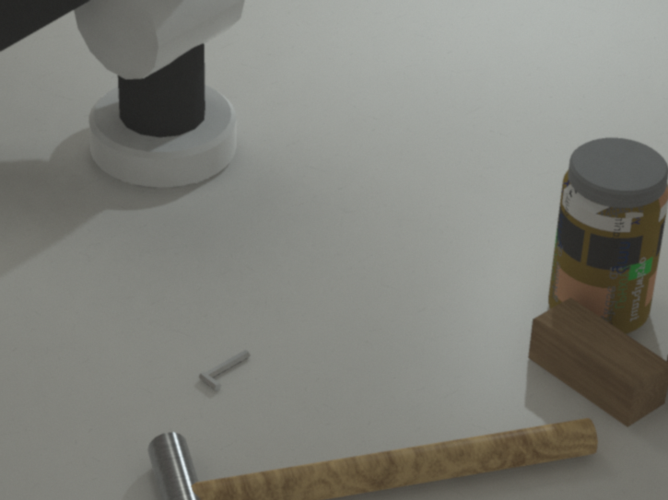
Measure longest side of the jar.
~0.13 metres.
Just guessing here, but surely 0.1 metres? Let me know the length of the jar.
~0.13 metres.
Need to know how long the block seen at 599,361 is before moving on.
~0.11 metres.
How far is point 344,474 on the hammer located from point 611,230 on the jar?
~0.26 metres.
